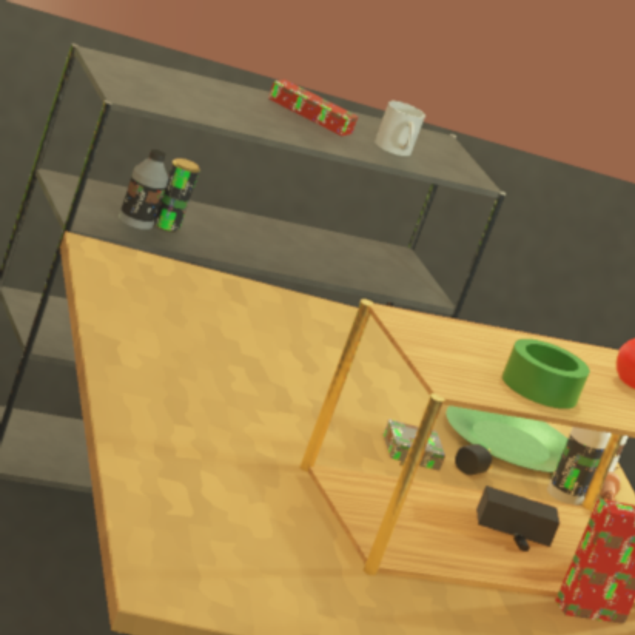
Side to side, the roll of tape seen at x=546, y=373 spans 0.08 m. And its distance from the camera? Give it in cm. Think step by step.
True span = 8.0 cm (given)
Opposite edges: (509, 359), (582, 388)
Span in pixels = √((582 − 509)² + (388 − 359)²) = 79 px
Focal length ≈ 2540 px
Depth = focal length × true span / span in pixels = 2540 × 8.0 / 79 = 257.2 cm
